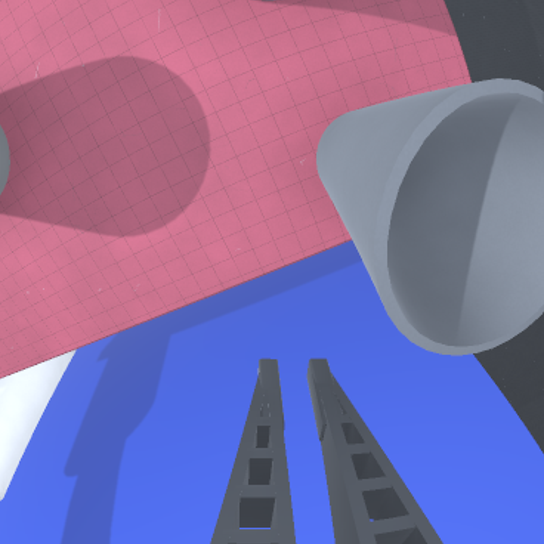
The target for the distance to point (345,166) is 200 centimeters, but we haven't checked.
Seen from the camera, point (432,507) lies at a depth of 21.5 centimeters.
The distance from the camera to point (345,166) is 10.2 centimeters.
